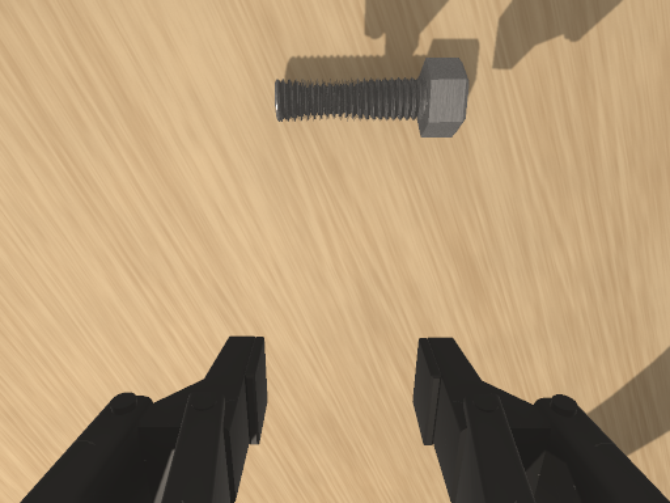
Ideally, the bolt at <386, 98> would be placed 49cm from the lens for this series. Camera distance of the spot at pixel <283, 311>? 27.3cm
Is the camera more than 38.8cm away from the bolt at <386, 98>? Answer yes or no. no
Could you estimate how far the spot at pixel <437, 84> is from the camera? 19.5cm
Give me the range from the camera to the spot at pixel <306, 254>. 25.9cm
